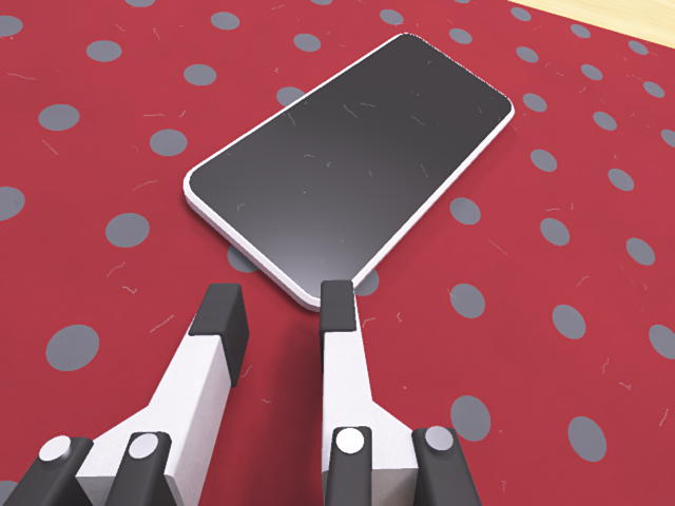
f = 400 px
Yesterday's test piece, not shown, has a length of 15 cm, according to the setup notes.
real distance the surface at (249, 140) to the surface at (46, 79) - 8.5 cm.
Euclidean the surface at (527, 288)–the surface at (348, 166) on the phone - 8.4 cm.
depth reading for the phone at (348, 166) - 15.7 cm.
